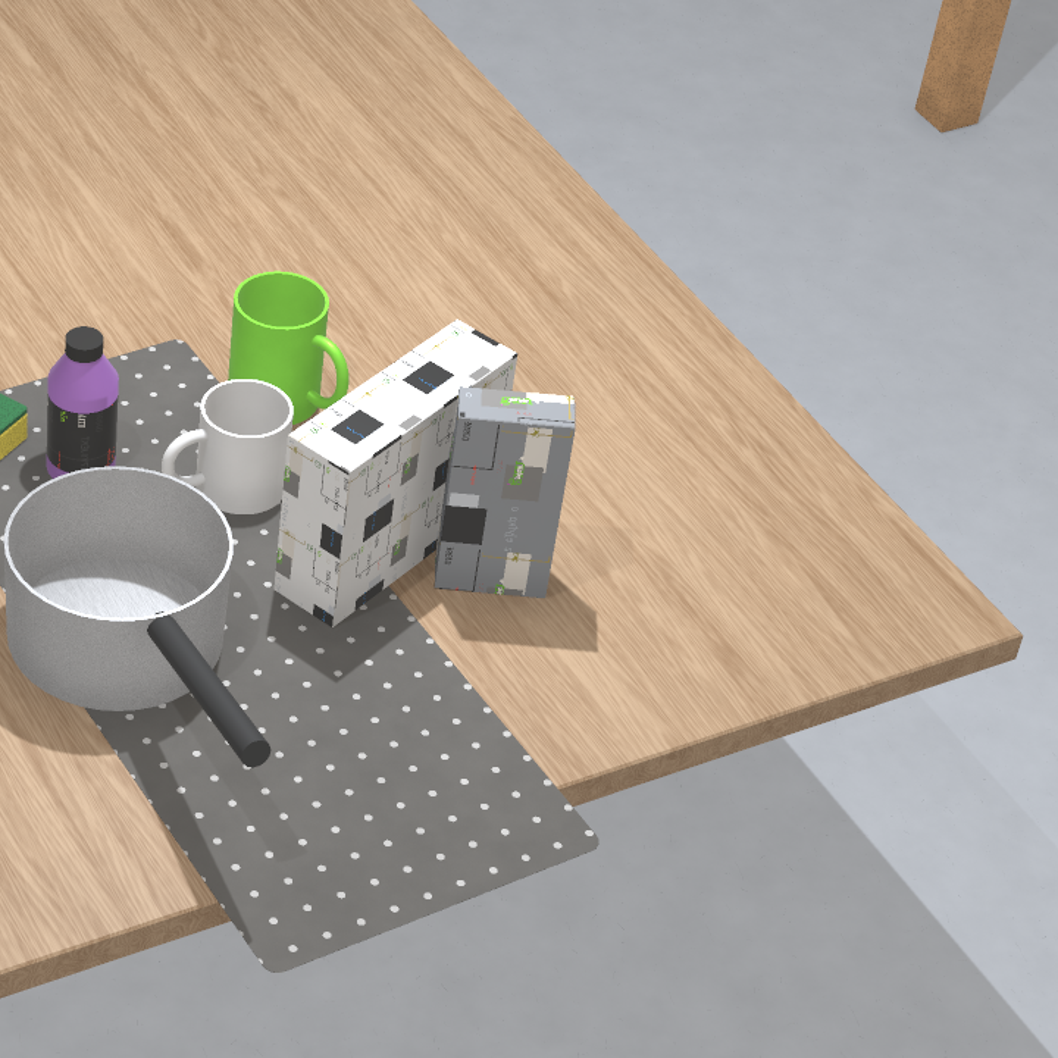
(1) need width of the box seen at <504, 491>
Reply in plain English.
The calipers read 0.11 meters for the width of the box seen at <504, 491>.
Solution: The physical width of the box seen at <504, 491> comes out to 0.11 meters.
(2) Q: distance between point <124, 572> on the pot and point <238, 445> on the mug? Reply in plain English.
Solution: Point <124, 572> on the pot and point <238, 445> on the mug are 0.17 meters apart.
